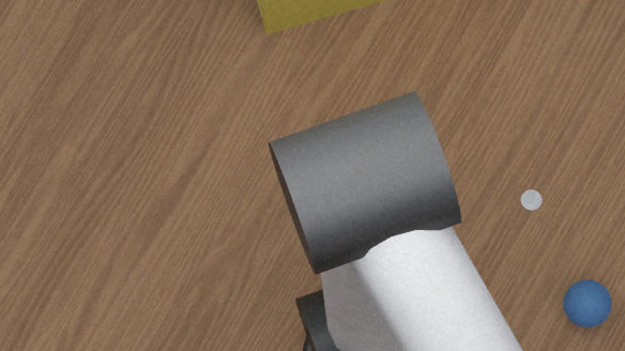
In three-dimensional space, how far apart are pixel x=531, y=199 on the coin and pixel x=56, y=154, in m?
approx. 0.43 metres
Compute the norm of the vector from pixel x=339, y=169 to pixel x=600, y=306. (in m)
approx. 0.7 metres
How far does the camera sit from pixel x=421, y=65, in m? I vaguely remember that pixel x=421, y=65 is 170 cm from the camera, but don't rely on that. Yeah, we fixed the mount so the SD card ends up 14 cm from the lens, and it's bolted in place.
approx. 2.5 metres
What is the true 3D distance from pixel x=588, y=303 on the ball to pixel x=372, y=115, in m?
approx. 0.67 metres
